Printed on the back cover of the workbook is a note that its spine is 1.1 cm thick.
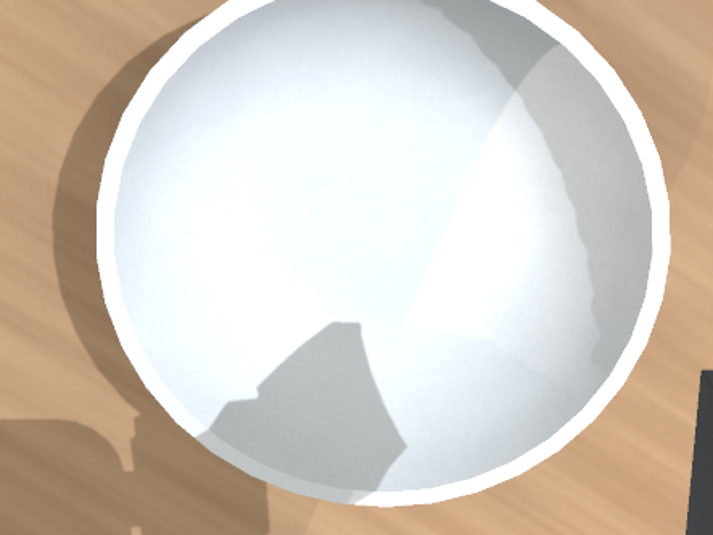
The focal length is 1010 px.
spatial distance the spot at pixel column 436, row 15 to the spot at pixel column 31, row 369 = 11 cm.
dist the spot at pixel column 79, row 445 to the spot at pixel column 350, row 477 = 6.3 cm.
